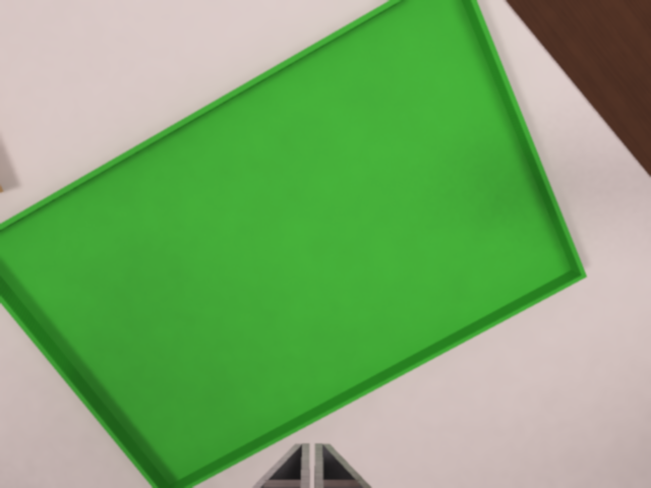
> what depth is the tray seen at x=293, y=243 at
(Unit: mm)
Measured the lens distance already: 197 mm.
The stated value is 197 mm.
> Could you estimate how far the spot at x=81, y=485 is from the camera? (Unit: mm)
The camera is 220 mm from the spot at x=81, y=485.
